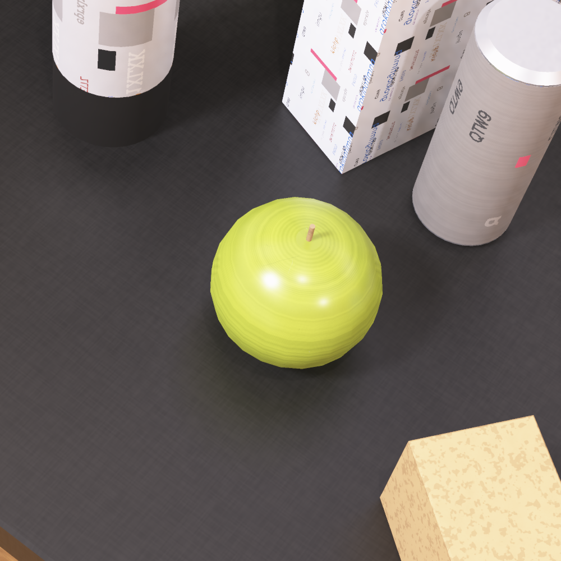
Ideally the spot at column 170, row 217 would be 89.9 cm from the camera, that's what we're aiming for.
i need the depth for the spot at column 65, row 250 about 66.4 cm
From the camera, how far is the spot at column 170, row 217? about 68.3 cm
